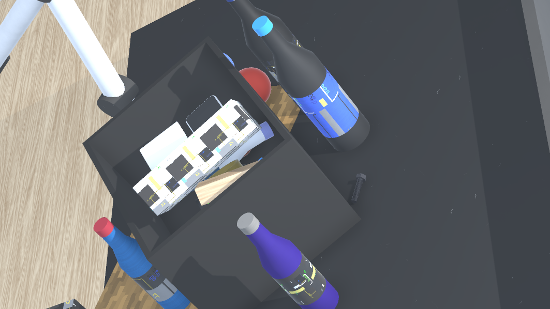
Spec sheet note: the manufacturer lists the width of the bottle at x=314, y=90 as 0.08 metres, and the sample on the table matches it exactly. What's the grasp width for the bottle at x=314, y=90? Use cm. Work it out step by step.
Real size ≈ 8.0 cm (as stated)
So the width is 8.0 cm.
